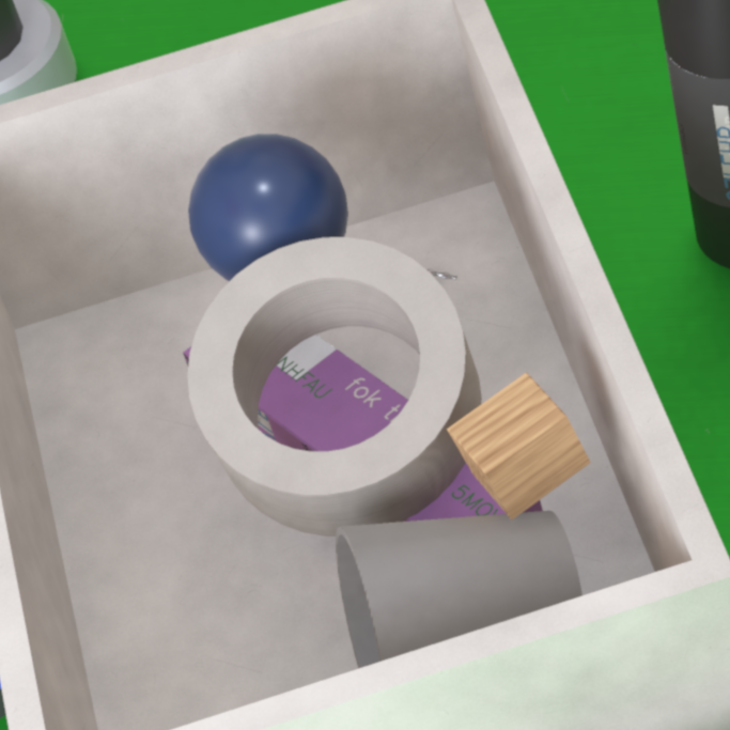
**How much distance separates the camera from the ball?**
Approx. 1109 mm

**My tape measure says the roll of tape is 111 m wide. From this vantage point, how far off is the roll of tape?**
Approx. 1117 mm

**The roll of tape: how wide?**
Roughly 111 mm. The 111 m figure must have the wrong number or unit.

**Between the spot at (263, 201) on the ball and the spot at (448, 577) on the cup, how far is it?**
Approx. 189 mm

